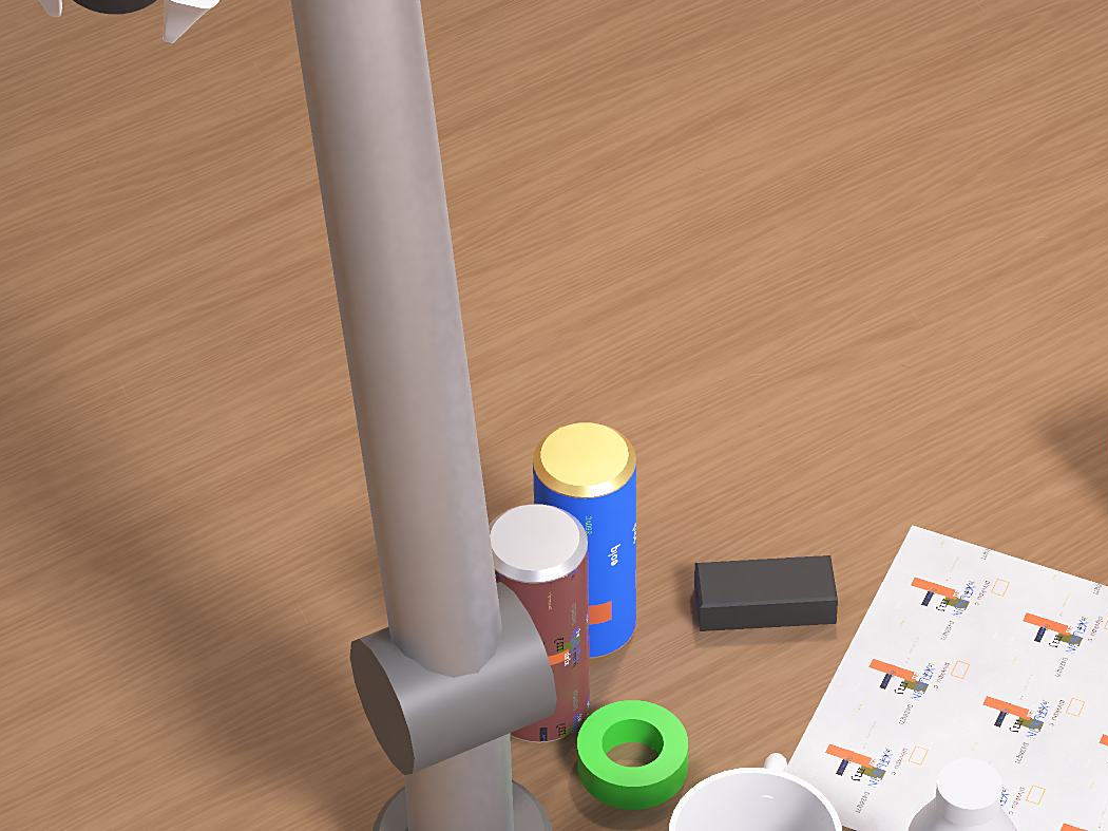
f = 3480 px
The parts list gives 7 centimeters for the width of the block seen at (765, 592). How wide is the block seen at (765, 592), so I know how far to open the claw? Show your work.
True size ≈ 7.0 cm (given)
No estimate is needed, so the answer is 7.0 cm.
